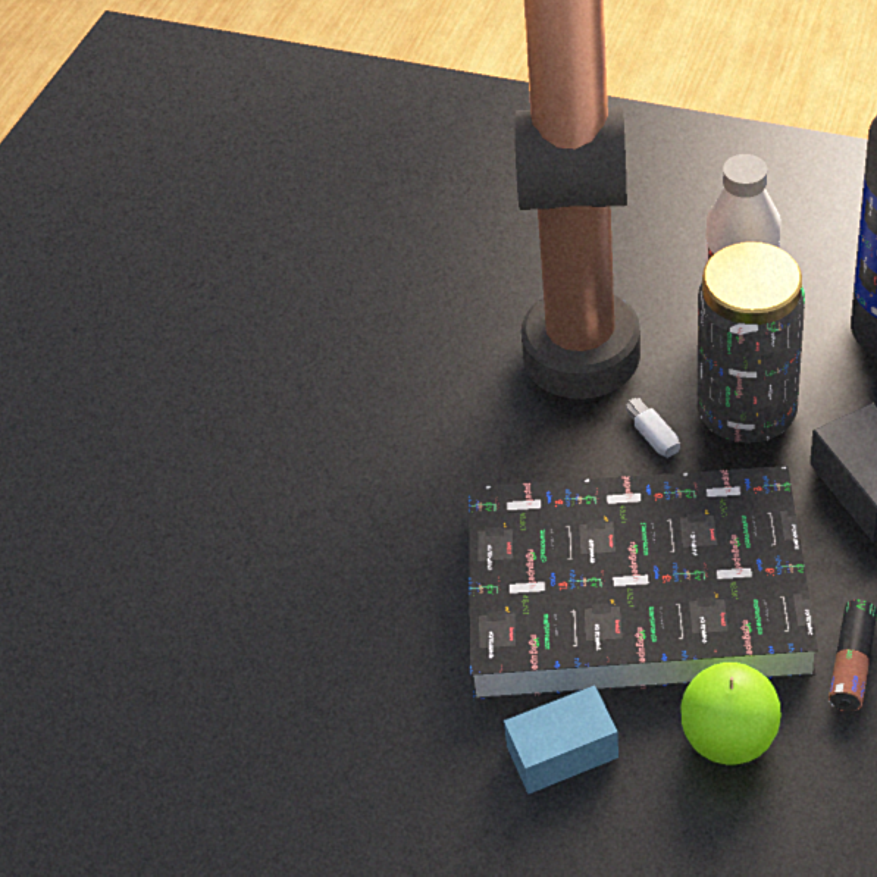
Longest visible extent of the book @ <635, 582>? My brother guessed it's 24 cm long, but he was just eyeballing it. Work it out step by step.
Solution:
Distance from the camera ≈ 119.8 cm
Edge pixels: (471, 593), (804, 571)
Apparent span = sqrt((804 - 471)^2 + (593 - 571)^2) = 334 px
Focal length ≈ 1880 px
Actual span = distance from the camera * apparent span / focal length = 119.8 * 334 / 1880 = 21.3 cm
